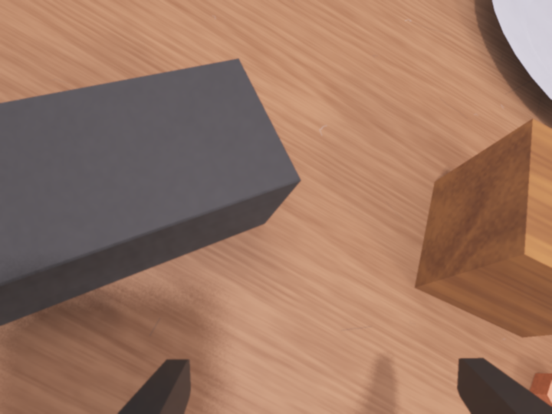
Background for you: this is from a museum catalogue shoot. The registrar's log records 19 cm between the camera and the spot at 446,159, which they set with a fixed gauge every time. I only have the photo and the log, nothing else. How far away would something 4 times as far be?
76 cm.
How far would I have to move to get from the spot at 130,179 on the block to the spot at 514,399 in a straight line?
About 10 cm.
